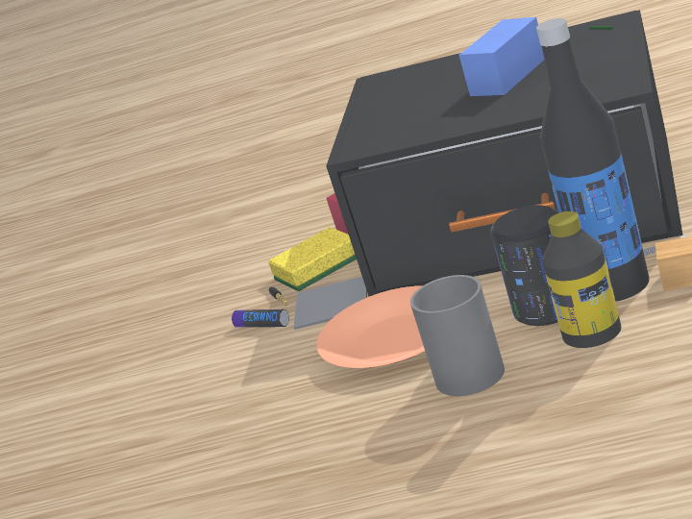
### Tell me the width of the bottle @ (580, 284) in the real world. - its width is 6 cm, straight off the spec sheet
The physical width of the bottle @ (580, 284) comes out to 6 cm.

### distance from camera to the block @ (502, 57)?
The camera depth at the block @ (502, 57) is 164 cm.

